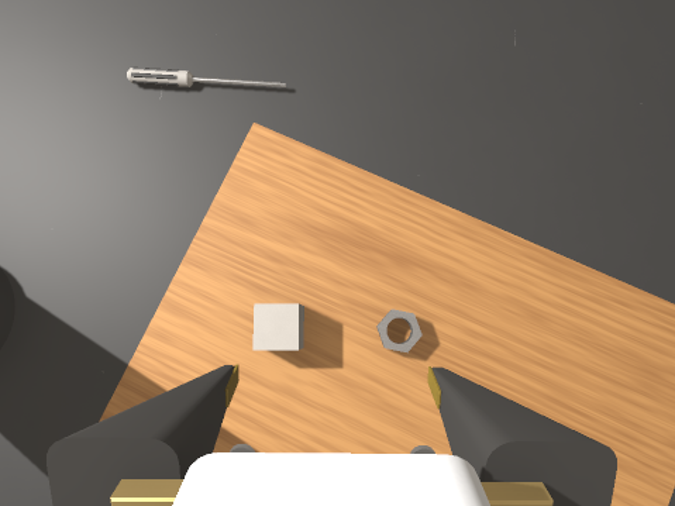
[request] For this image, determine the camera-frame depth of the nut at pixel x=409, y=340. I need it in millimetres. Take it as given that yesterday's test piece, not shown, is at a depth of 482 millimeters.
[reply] 307
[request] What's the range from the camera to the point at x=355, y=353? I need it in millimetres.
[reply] 321
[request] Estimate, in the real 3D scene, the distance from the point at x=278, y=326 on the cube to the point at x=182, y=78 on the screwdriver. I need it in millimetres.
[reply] 196
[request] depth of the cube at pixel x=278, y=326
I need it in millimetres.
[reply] 297
